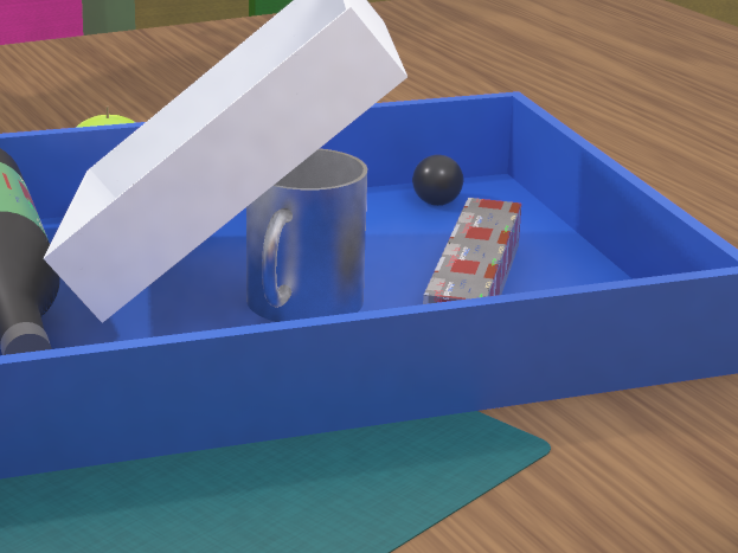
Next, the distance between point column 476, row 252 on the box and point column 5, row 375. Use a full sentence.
Between point column 476, row 252 on the box and point column 5, row 375, the distance is 15.3 inches.
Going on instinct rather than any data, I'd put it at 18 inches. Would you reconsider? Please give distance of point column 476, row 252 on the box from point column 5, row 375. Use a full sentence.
The distance from point column 476, row 252 on the box to point column 5, row 375 is 15.3 inches.
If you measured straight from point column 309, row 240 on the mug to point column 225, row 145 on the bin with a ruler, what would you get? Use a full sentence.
In the real scene, point column 309, row 240 on the mug and point column 225, row 145 on the bin are separated by 5.1 inches, point to point.
